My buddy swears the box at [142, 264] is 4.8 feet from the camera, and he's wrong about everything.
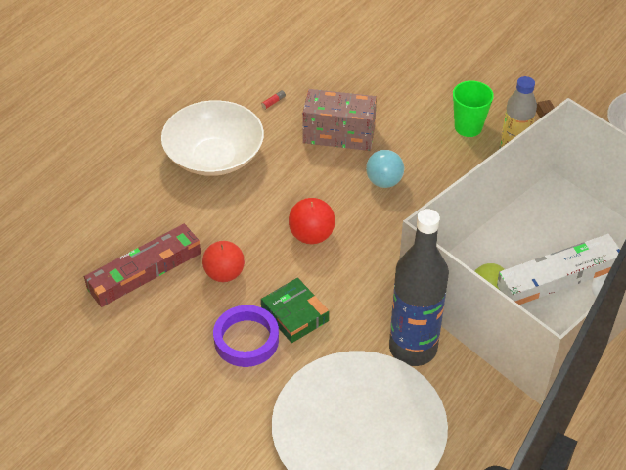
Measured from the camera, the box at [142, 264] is 5.9 feet away.
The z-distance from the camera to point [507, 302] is 5.2 feet.
